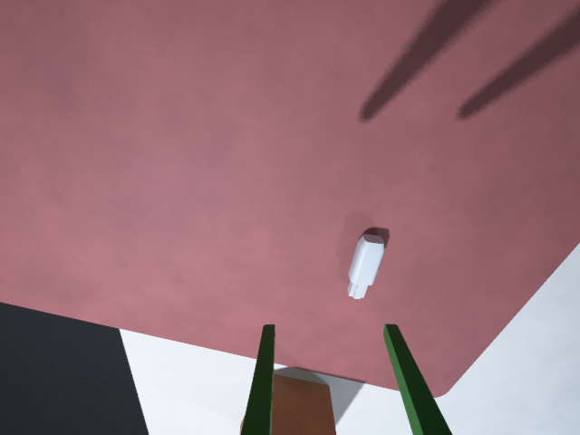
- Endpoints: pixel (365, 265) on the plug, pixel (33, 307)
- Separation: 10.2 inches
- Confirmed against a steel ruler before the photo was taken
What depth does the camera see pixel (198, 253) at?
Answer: That's 10.2 inches.
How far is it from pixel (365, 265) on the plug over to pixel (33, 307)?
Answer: No need to estimate: it's 10.2 inches.
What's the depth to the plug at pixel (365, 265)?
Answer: 9.9 inches from the camera.
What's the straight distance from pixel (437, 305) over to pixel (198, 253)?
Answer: 7.8 inches
